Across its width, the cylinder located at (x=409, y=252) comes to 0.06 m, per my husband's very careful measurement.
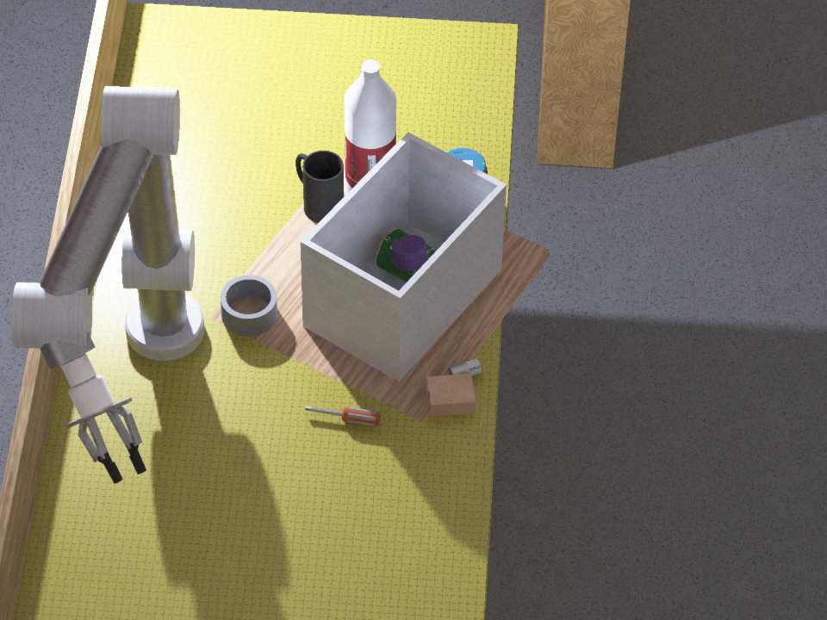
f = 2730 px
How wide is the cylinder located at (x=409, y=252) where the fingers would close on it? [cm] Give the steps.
Physical size = 6.0 cm (as stated)
There's nothing to calculate: the width is 6.0 cm.
